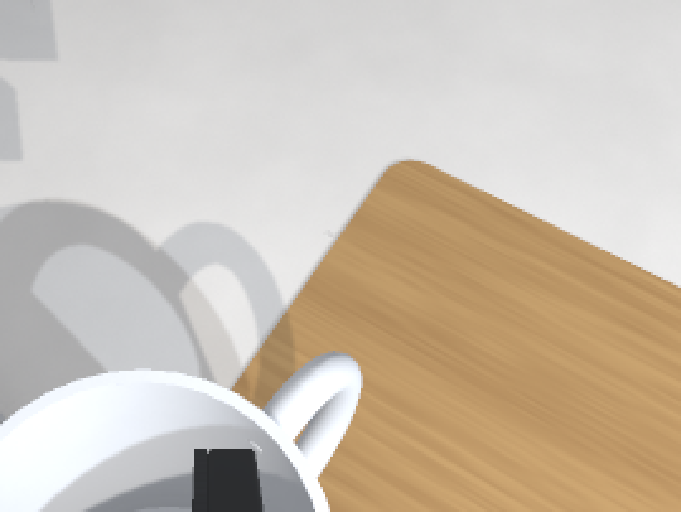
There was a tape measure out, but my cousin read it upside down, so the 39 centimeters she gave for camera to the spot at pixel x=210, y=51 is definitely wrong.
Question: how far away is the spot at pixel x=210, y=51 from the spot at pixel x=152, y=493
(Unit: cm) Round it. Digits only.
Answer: 18

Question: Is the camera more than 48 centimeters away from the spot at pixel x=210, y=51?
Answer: no

